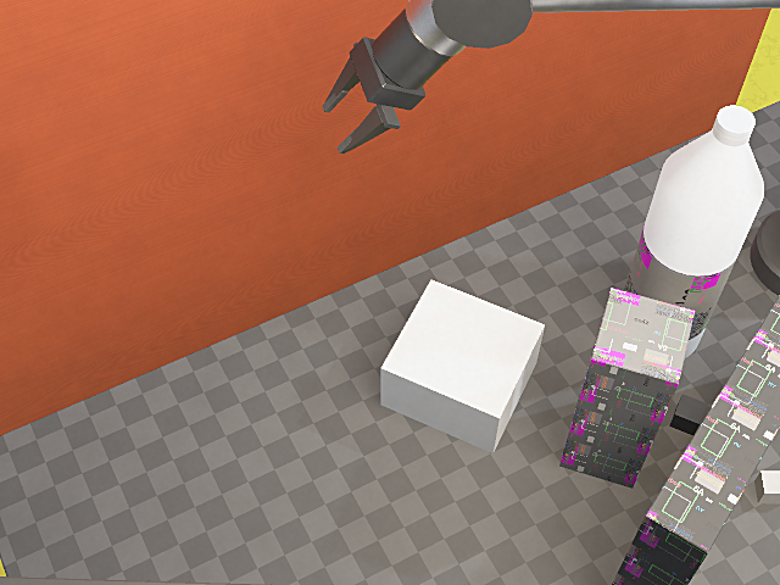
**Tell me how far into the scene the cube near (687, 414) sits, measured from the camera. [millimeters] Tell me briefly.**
It's roughly 1078 mm from the lens.

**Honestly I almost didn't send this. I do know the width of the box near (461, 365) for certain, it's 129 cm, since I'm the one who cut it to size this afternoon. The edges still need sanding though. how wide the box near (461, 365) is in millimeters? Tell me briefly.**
That 129 cm doesn't fit this picture. I'd estimate 129 mm.

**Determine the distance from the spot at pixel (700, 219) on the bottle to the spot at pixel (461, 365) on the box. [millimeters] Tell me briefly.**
Somewhere around 254 mm.

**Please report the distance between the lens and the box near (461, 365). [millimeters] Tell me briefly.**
Approximately 1051 mm.

